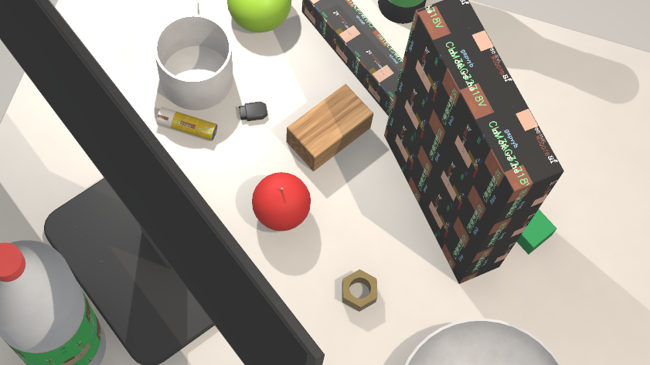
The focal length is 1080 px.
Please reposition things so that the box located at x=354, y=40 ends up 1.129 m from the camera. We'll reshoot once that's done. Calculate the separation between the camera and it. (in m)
The box located at x=354, y=40 sits 1.312 m from the camera.
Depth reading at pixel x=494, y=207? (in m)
Pixel x=494, y=207 sits 1.043 m from the camera.
